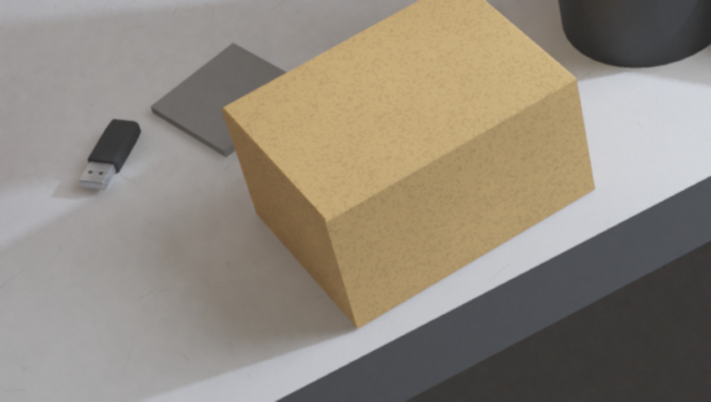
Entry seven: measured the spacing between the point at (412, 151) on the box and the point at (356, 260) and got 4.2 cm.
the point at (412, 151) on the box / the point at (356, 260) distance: 4.2 cm
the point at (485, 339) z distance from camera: 47.1 cm
